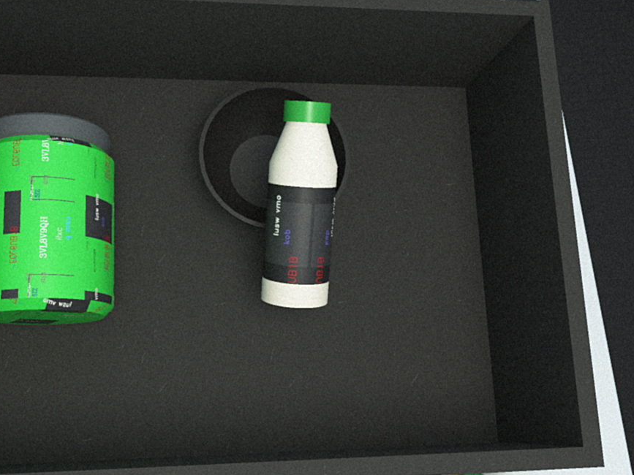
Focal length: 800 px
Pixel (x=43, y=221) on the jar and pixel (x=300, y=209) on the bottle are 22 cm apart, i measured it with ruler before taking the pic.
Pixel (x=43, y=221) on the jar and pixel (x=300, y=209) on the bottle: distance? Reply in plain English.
I get 22 cm.

